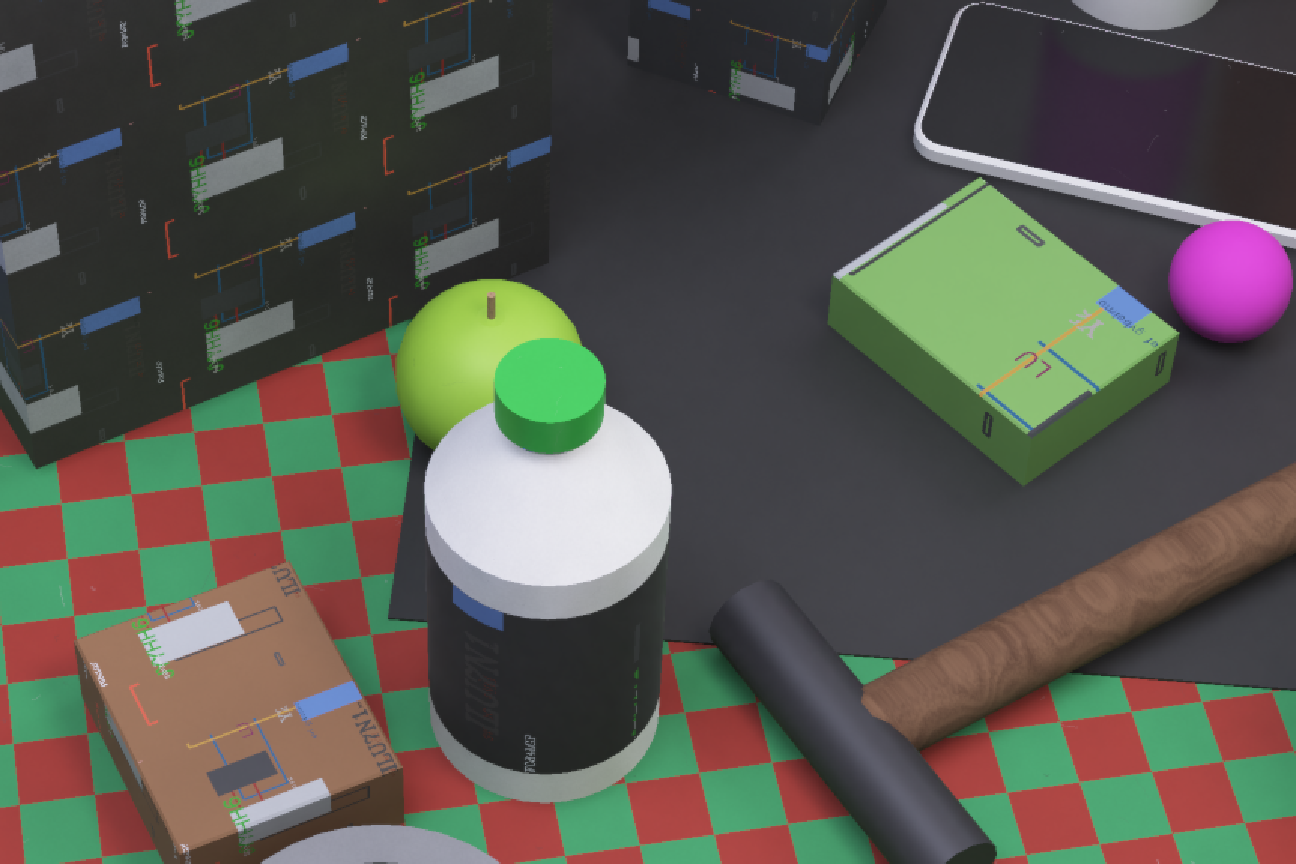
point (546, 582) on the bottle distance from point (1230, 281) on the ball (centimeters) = 29
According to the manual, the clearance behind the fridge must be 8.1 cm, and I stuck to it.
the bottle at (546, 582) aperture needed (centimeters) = 6.7
